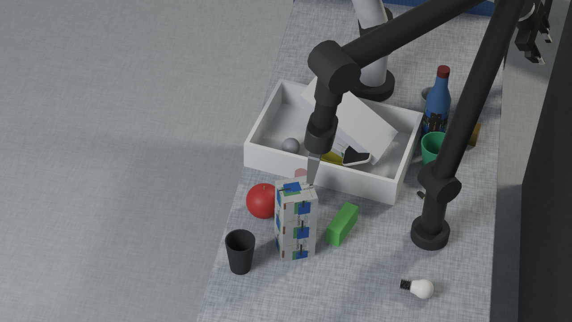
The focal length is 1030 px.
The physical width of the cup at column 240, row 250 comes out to 0.06 metres.
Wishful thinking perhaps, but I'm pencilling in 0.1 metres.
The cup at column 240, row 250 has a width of 0.06 metres.
